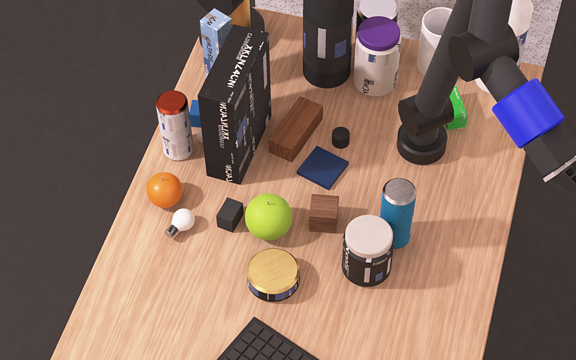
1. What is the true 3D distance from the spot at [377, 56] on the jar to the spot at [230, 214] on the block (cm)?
38
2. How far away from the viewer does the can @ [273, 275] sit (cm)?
178
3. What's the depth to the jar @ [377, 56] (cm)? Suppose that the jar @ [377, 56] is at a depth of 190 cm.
190
